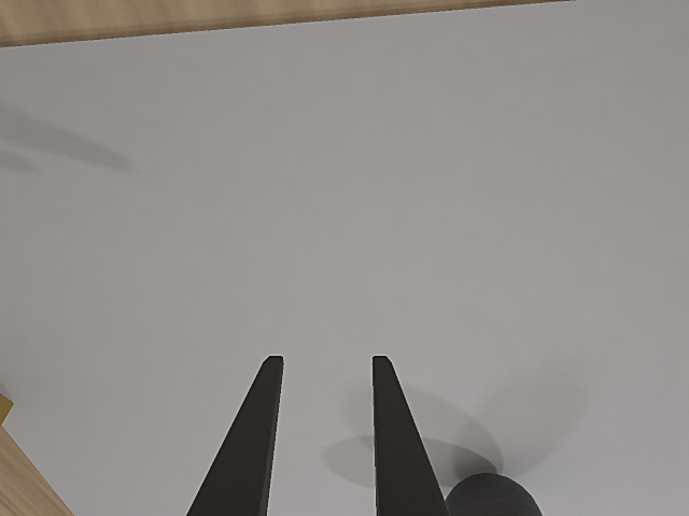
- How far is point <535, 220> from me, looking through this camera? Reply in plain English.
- Roughly 142 mm from the viewpoint.
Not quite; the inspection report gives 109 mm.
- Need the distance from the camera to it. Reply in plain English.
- From what you told me, 109 mm.
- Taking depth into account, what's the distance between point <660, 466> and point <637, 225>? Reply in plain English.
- 100 mm
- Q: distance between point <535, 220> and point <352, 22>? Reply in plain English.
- It comes to 54 mm.
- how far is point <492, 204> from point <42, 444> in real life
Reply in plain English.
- Straight line: 144 mm.
